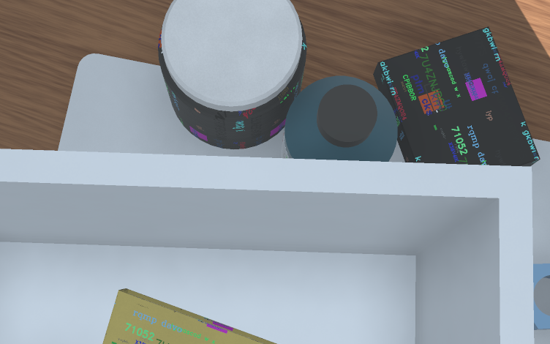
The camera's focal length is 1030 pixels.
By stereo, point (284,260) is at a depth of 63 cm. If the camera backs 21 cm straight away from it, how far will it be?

84 cm

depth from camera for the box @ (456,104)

62.5 cm

